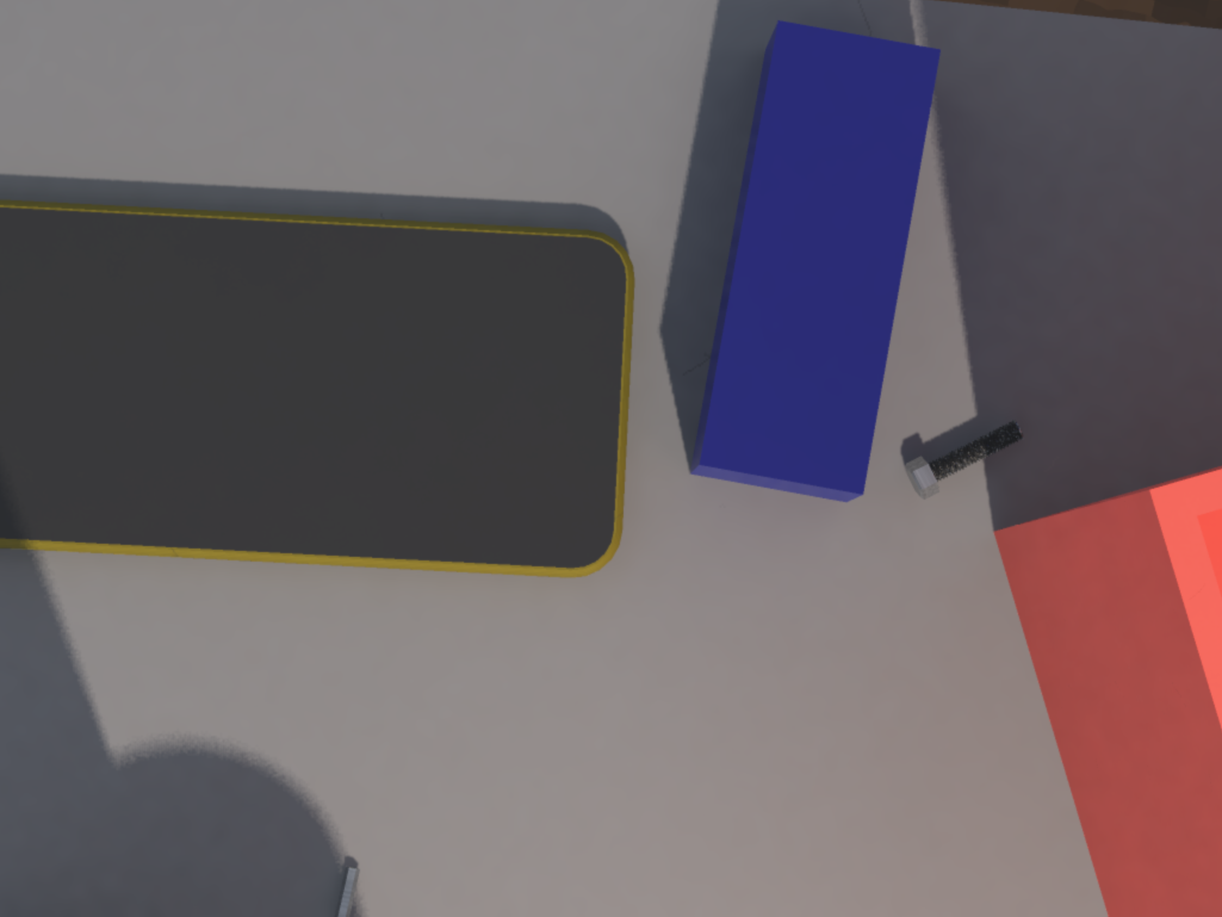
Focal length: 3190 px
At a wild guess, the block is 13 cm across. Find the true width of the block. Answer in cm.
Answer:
3.7 cm
